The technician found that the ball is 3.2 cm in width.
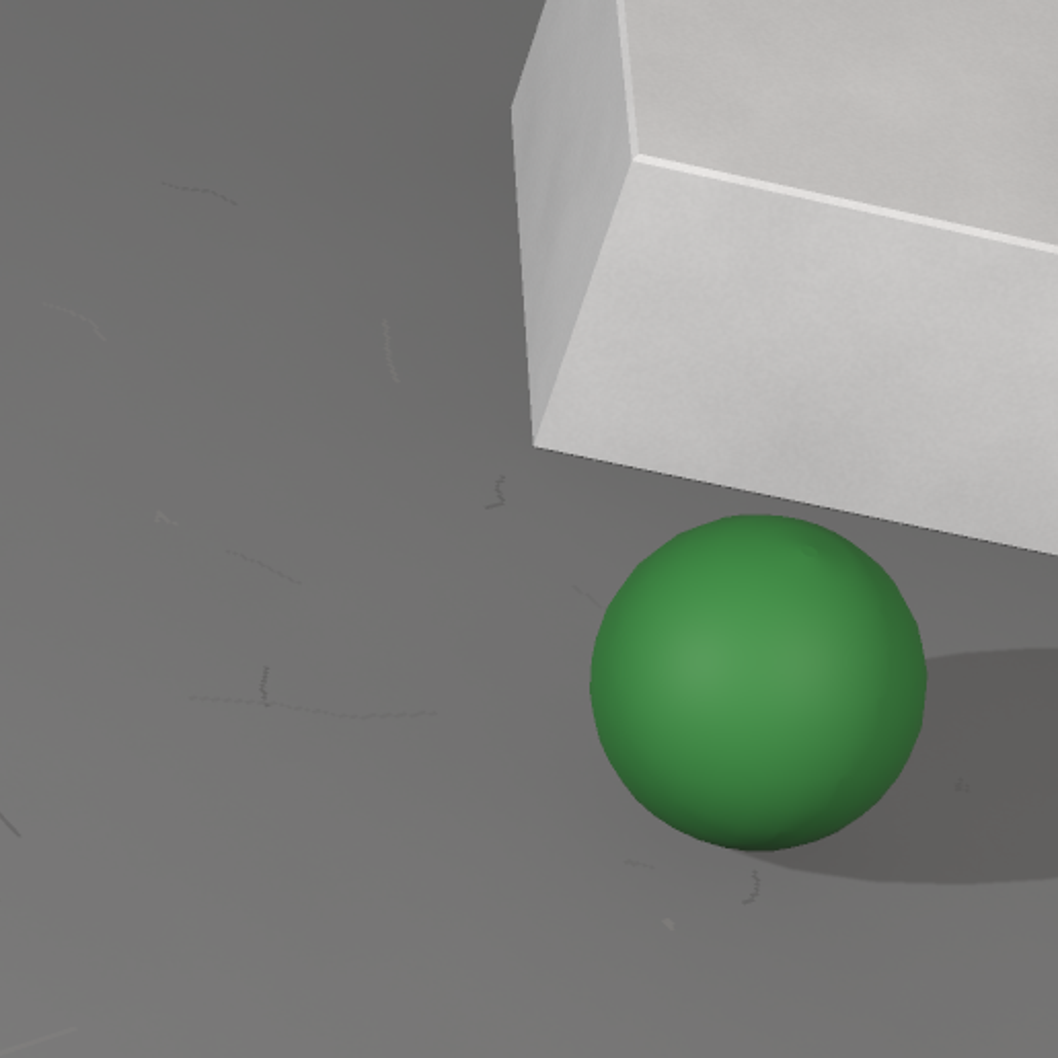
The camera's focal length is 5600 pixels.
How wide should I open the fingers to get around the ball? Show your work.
True span = 3.2 cm (your figure)
Answer: 3.2 cm
